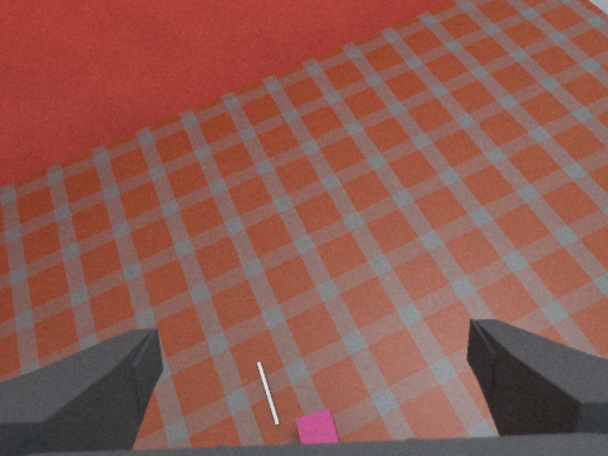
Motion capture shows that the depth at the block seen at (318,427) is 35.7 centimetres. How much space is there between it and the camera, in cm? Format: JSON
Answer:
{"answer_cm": 35.7}
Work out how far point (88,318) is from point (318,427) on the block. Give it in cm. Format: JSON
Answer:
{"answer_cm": 24.7}
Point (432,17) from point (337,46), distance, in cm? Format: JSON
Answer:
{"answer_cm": 17.7}
